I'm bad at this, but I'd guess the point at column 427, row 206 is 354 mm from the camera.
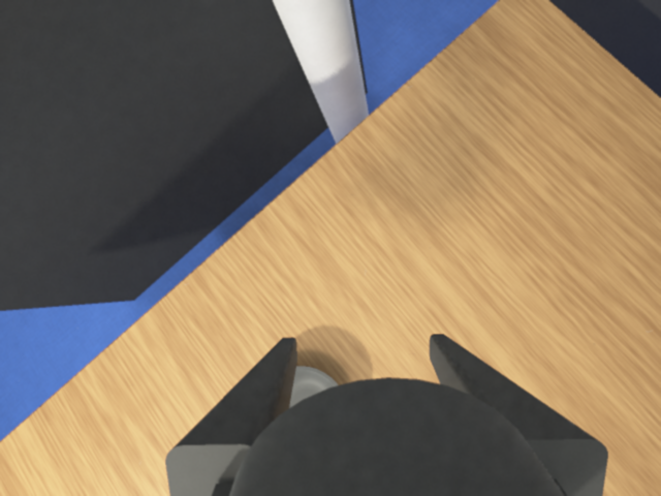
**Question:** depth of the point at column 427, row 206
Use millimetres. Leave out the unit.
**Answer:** 362

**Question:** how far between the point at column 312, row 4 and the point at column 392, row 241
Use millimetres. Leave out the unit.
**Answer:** 281

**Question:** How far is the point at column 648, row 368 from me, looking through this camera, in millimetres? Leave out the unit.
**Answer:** 319

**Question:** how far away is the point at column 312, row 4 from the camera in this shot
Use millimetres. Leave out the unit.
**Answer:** 420

